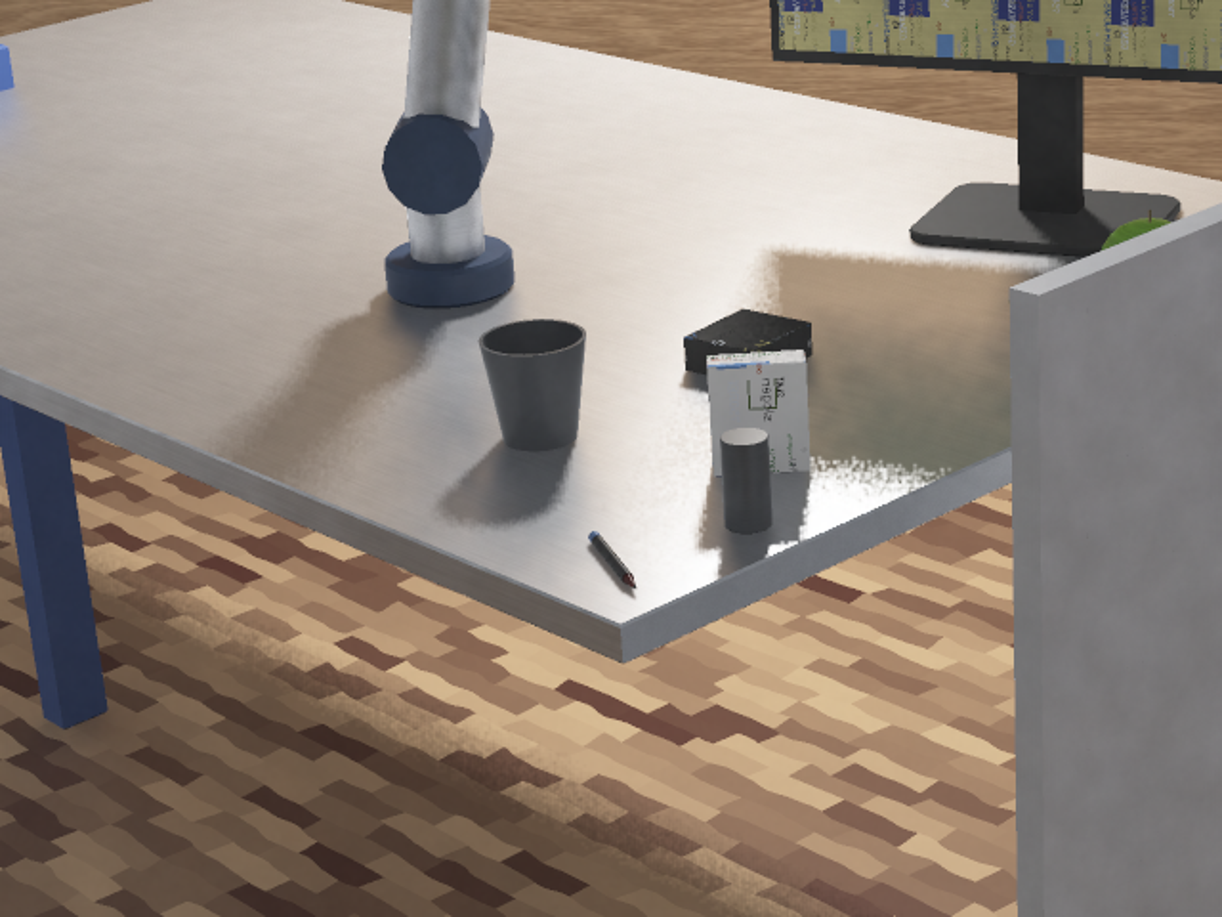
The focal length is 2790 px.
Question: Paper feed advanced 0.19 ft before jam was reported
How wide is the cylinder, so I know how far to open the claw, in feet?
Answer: 0.1

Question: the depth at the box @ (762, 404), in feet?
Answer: 6.7

